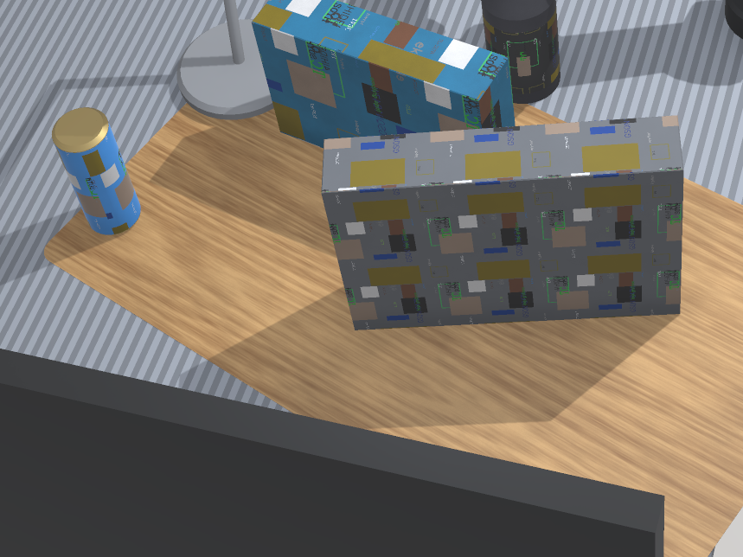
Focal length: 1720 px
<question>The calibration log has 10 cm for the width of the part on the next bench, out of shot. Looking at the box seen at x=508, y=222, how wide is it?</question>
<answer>28 cm</answer>
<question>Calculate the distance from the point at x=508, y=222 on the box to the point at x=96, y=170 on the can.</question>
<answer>40 cm</answer>
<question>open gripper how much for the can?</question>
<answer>5 cm</answer>
